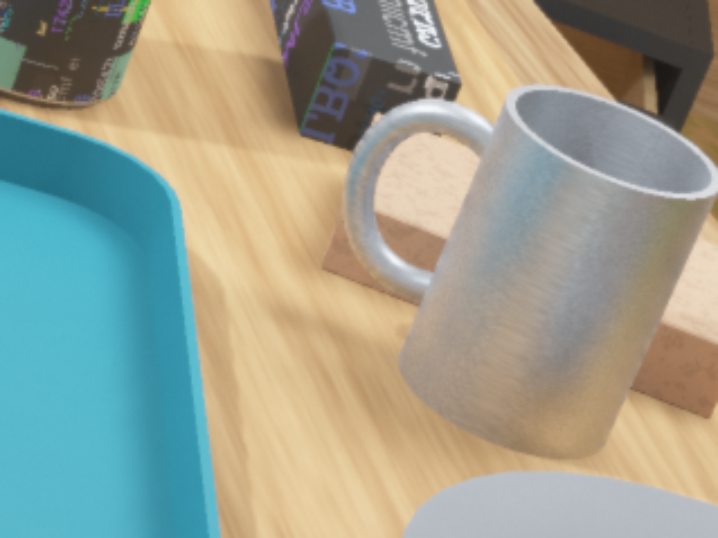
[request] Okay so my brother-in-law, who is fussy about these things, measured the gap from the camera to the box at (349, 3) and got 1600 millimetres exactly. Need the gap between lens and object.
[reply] 1600 millimetres
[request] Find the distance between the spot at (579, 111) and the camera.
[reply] Around 1380 millimetres
